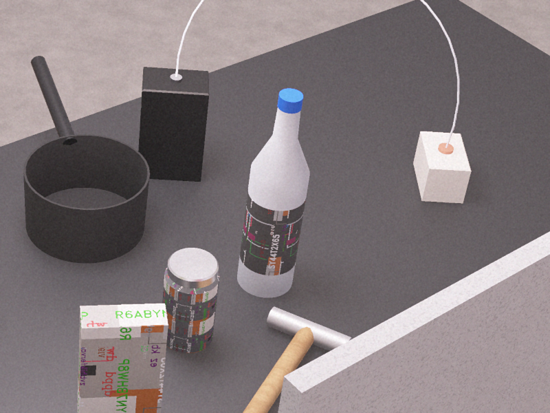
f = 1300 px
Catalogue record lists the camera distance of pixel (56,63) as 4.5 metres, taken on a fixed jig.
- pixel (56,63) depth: 4.5 metres
